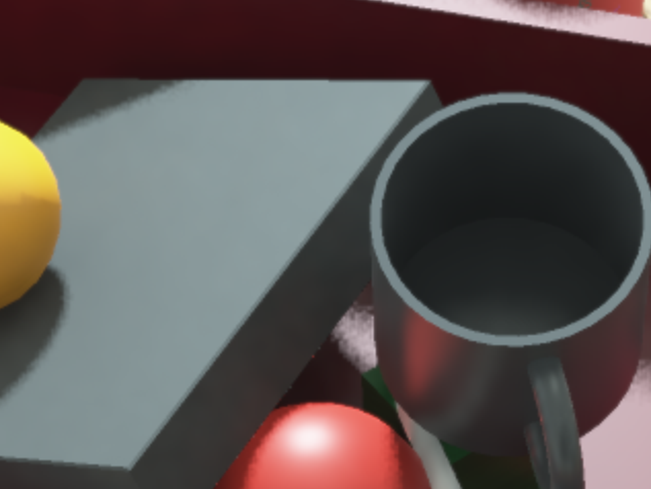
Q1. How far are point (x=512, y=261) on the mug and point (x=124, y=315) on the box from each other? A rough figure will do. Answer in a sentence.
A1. I get 12cm.

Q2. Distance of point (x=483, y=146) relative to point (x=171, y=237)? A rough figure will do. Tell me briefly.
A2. 11cm

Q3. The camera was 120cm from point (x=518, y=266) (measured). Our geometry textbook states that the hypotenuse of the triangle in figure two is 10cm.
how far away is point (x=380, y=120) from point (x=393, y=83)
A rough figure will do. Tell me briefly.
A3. Straight line: 2cm.

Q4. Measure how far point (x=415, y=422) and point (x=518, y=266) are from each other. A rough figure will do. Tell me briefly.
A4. Straight line: 6cm.

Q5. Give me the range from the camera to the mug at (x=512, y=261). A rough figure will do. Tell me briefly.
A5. Depth: 120cm.

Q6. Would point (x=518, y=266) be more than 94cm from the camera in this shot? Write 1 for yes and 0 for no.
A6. 1

